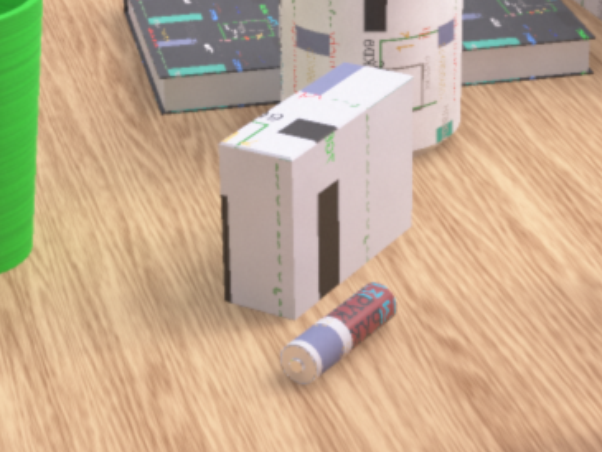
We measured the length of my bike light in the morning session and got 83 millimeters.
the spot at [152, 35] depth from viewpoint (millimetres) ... 900
